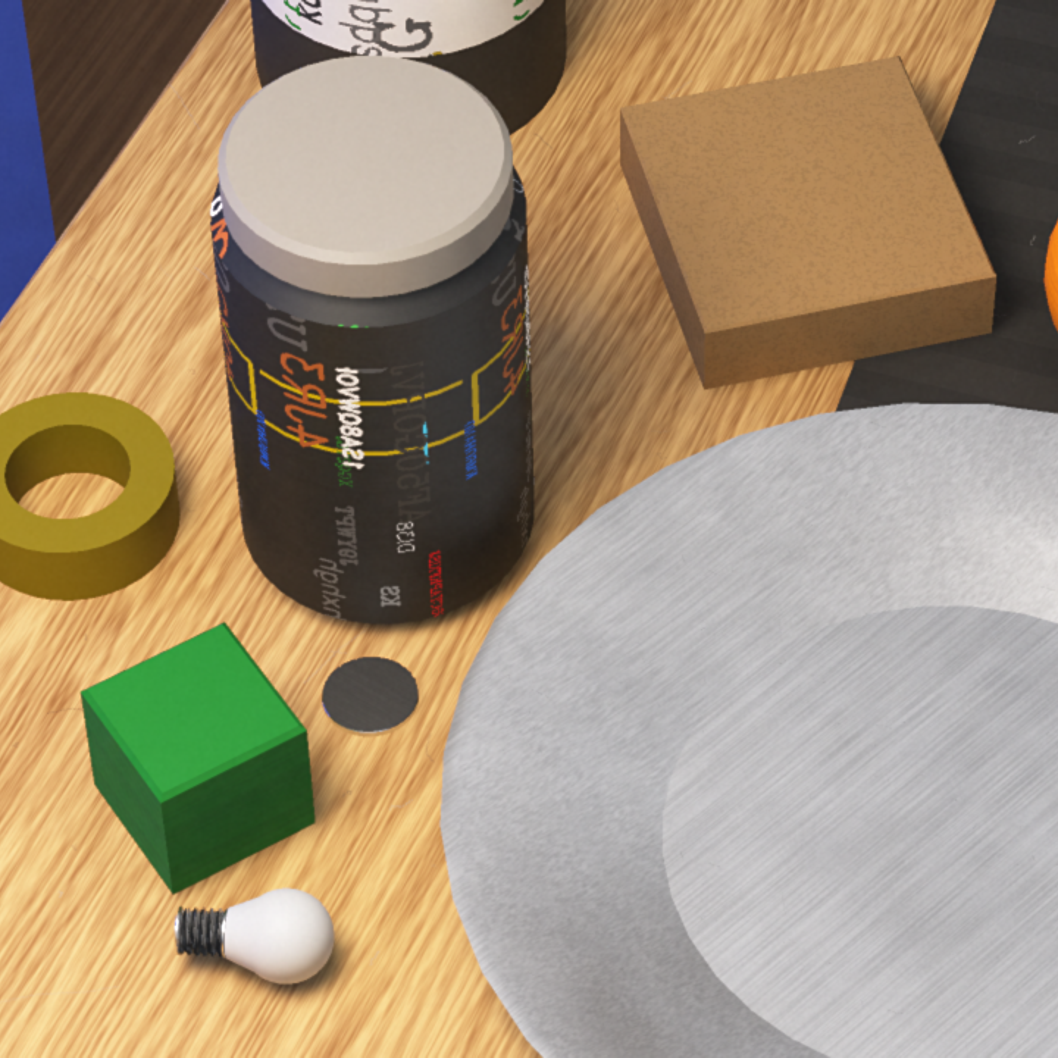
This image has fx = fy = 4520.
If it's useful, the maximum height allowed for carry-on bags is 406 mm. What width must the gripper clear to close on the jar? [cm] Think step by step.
Distance from the camera ~ 108.8 cm
Opposite edges: (224, 343), (529, 335)
Apparent size = sqrt((529 - 224)**2 + (343 - 335)**2) = 305 px
True size = distance from the camera * apparent size / focal length = 108.8 * 305 / 4520 = 7.3 cm
